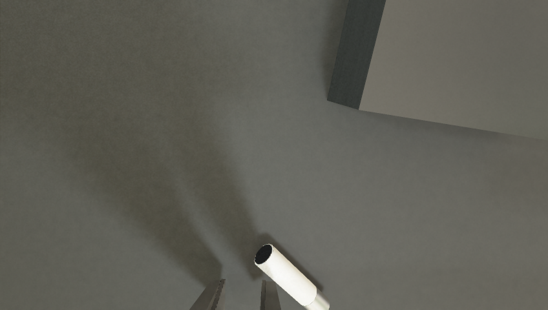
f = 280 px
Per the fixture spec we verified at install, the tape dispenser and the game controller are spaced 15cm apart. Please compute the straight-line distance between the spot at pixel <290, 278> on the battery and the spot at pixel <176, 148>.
The direct distance between the spot at pixel <290, 278> on the battery and the spot at pixel <176, 148> works out to 7.2cm.
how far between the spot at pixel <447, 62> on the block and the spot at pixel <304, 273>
In the real scene, the spot at pixel <447, 62> on the block and the spot at pixel <304, 273> are separated by 10.5cm, point to point.
